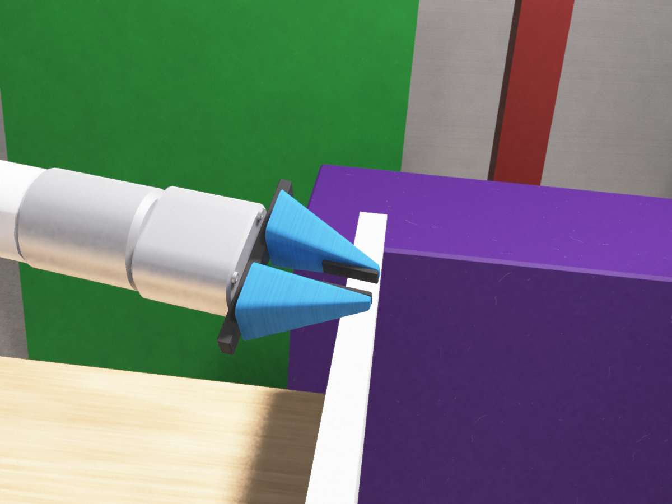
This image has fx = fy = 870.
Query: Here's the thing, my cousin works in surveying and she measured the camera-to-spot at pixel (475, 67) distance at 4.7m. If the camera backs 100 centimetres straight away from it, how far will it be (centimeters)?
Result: 570 centimetres
